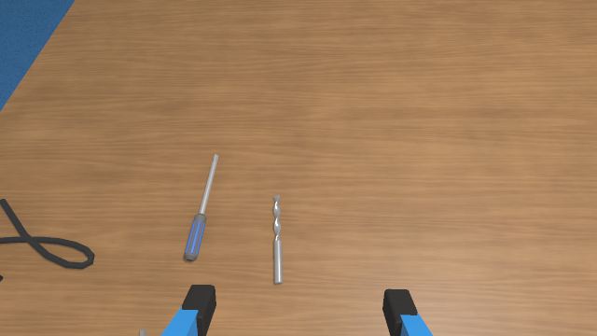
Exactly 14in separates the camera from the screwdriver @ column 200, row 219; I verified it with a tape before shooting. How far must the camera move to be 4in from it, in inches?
10in.
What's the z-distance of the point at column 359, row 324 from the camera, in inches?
12in.
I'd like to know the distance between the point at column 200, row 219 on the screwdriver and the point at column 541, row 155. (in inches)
15in.
